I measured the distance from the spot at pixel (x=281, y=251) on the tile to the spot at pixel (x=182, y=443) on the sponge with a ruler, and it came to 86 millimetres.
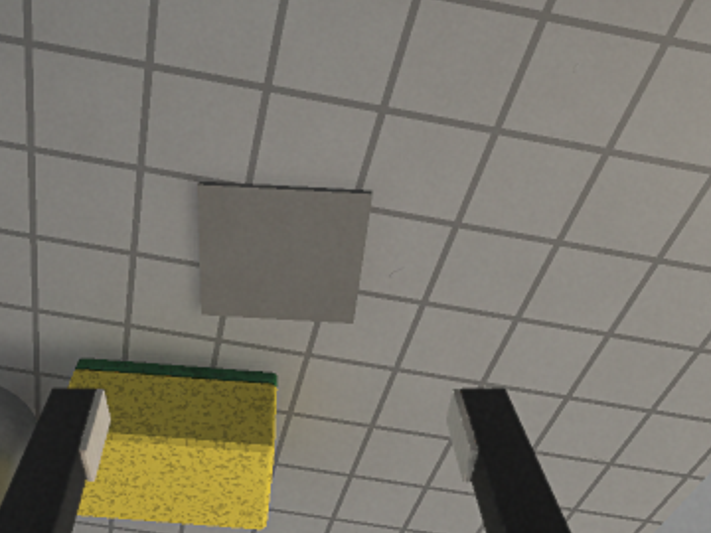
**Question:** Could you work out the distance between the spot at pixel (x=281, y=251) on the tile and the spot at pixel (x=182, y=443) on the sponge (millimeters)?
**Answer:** 86 millimetres

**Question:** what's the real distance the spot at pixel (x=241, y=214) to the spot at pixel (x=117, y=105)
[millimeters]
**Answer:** 59 millimetres

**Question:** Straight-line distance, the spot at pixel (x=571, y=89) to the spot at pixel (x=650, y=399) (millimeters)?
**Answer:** 162 millimetres

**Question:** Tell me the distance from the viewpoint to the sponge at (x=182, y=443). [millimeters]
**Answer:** 254 millimetres

